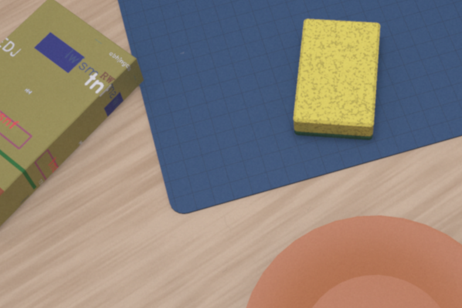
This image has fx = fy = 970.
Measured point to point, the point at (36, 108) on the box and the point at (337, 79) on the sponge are 23.9 centimeters apart.
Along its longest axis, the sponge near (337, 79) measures 9.9 centimeters.
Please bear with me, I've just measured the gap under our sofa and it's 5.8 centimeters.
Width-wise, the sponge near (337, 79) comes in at 6.2 centimeters.
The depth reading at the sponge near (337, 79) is 76.6 centimeters.
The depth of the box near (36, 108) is 76 centimeters.
